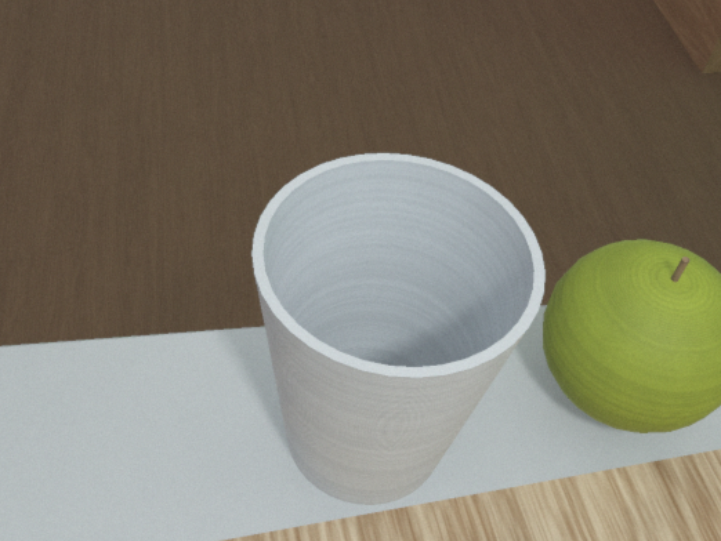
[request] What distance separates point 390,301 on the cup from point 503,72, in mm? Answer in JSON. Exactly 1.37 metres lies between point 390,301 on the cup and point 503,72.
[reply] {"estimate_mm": 1370}
